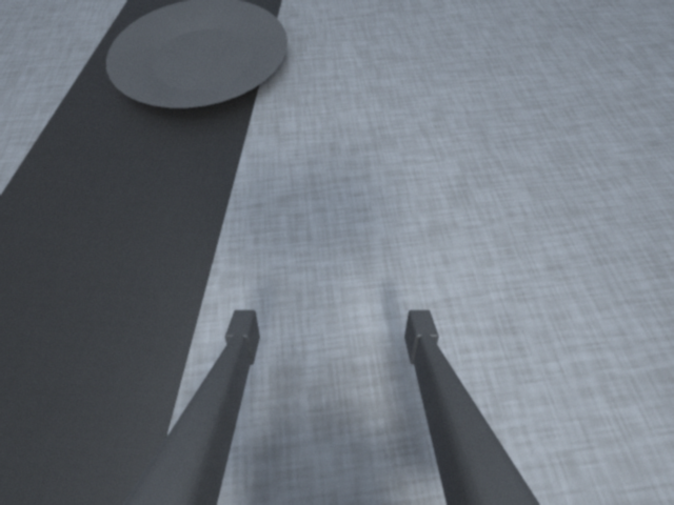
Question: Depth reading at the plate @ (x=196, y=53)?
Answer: 15 inches

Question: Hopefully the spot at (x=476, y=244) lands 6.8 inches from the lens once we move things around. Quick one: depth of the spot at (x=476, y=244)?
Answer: 10.7 inches

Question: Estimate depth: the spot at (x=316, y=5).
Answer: 17 inches

